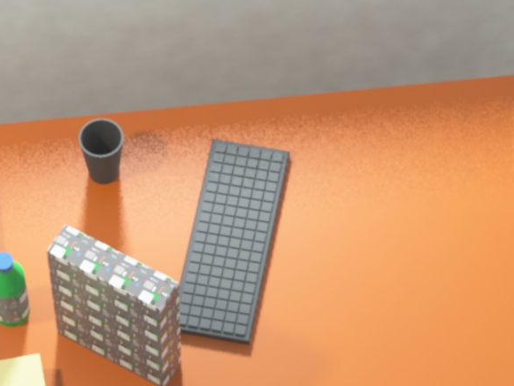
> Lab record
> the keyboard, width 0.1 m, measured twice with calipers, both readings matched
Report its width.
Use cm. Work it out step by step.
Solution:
Real span ≈ 10.0 cm, as given
There's nothing to calculate: the width is 10.0 cm.
